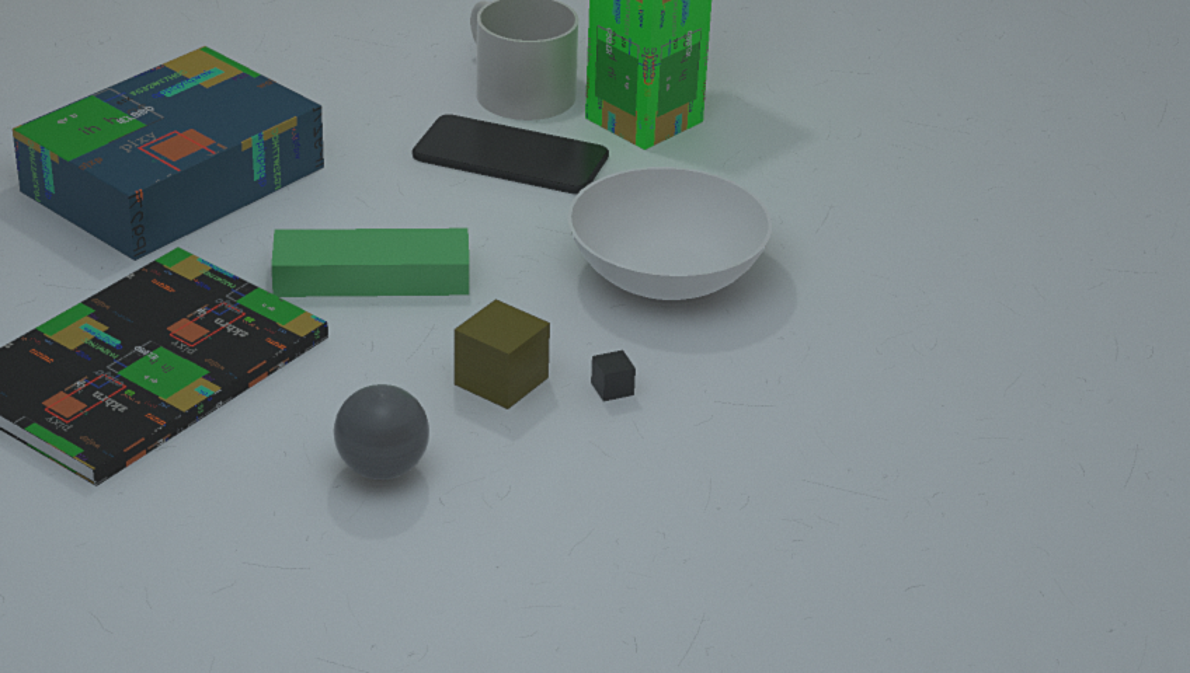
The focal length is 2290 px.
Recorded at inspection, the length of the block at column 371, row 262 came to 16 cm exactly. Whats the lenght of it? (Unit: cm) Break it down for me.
Physical size ≈ 16.0 cm (given)
So the length is 16.0 cm.
